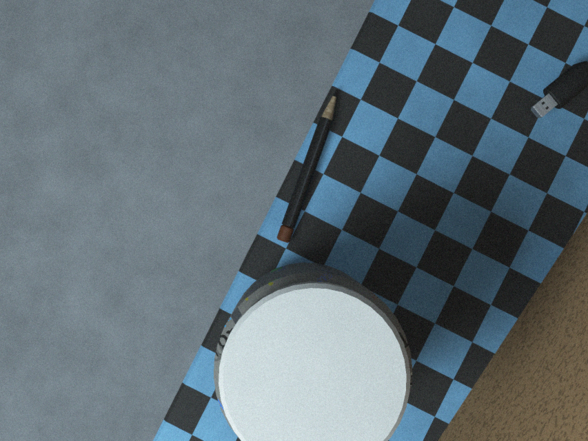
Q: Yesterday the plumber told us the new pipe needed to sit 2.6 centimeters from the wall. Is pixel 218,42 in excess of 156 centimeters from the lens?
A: No
